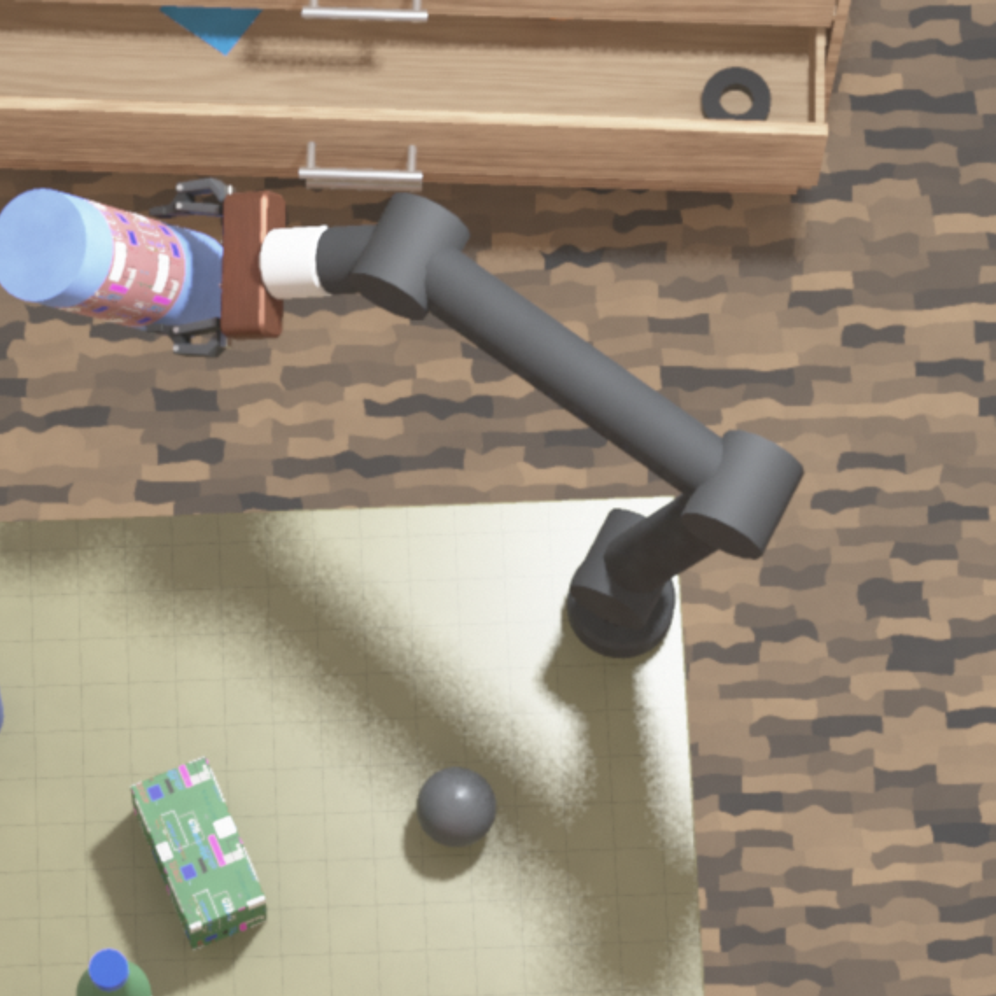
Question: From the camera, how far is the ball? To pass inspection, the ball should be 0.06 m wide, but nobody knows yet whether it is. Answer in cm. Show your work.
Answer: True size ~ 6.5 cm
Endpoints: (417, 806), (496, 806)
Apparent size = 496 - 417 = 79 px
Focal length ~ 5640 px
Depth = focal length * true size / apparent size = 5640 * 6.5 / 79 = 464.1 cm
